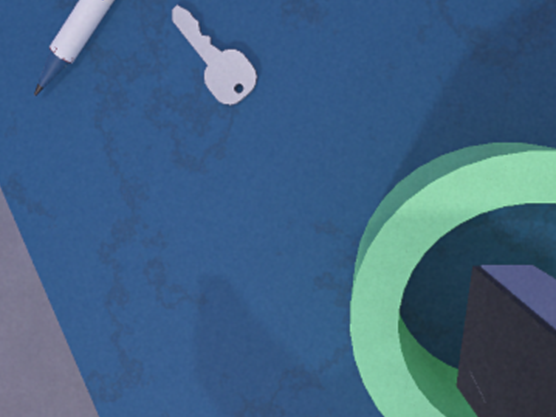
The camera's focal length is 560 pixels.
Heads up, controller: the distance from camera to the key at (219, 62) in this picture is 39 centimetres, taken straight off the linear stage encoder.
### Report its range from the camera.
39 centimetres.

